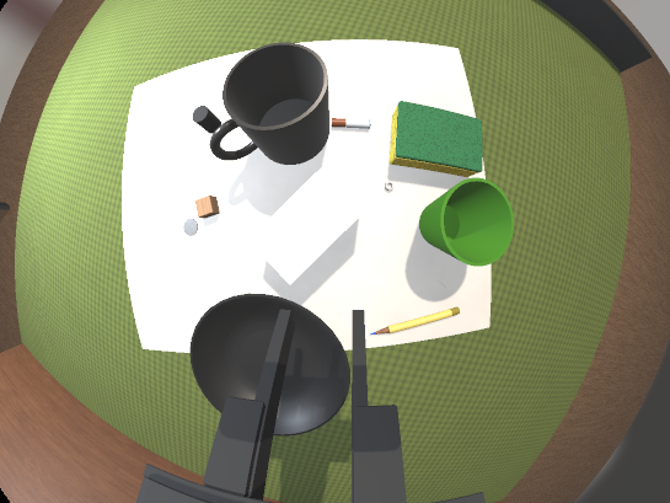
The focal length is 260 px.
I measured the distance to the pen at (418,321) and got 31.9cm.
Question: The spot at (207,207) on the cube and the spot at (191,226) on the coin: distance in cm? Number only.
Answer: 4.6

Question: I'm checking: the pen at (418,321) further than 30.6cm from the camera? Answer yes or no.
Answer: yes

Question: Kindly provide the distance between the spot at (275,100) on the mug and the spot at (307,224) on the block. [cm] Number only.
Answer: 18.5

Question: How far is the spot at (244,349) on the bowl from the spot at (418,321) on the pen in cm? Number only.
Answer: 23.4

